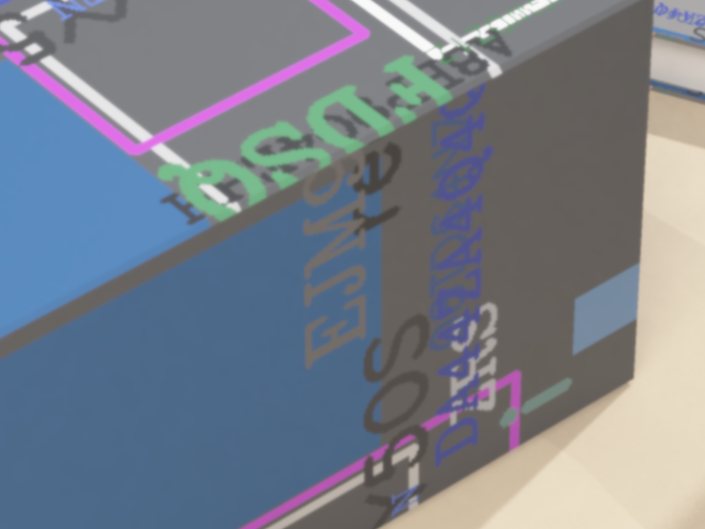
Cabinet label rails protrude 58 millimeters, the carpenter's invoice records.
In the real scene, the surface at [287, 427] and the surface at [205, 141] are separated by 47 millimeters, point to point.
